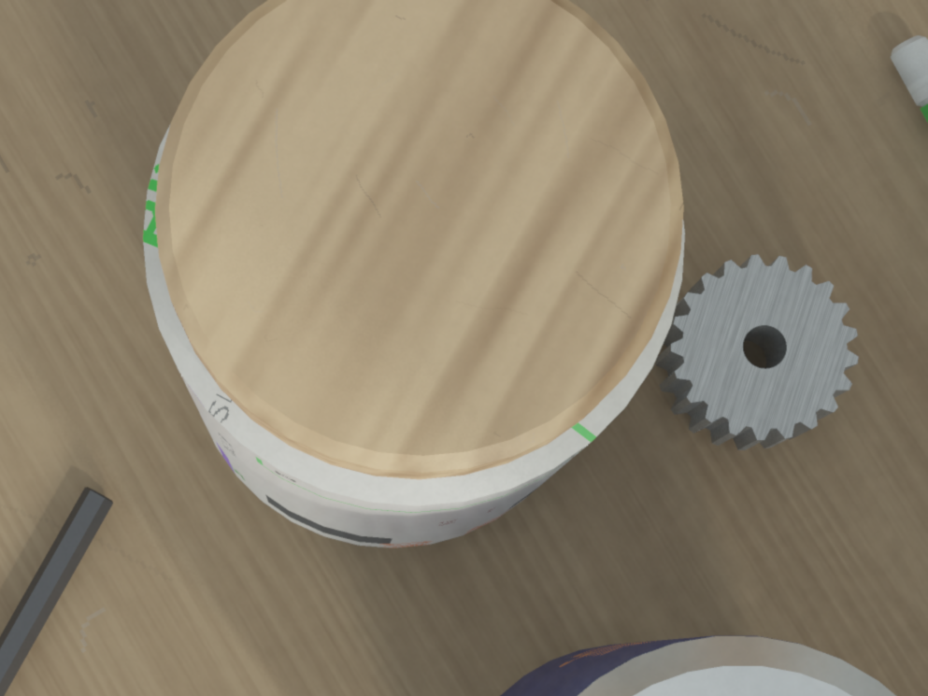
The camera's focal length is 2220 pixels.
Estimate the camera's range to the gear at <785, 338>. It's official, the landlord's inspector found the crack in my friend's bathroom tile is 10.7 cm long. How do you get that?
Actual span ≈ 3.7 cm
Edge pixels: (690, 422), (830, 282)
Span in pixels = √((830 - 690)² + (422 - 282)²) = 198 px
Depth = focal length × actual span / span in pixels = 2220 × 3.7 / 198 = 41.5 cm
